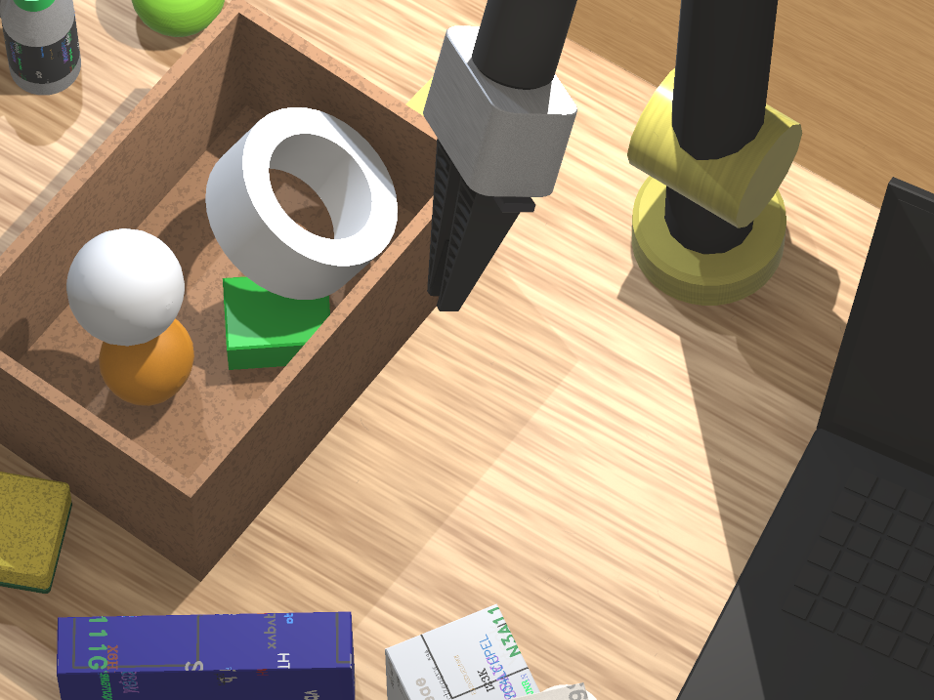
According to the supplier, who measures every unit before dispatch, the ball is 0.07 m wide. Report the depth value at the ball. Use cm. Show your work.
True size ~ 7.0 cm (as stated)
Opposite edges: (73, 261), (177, 313)
Size in the image = sqrt((177 - 73)**2 + (313 - 261)**2) = 116 px
Focal length ~ 5170 px
Depth = focal length * true size / size in the image = 5170 * 7.0 / 116 = 312.0 cm
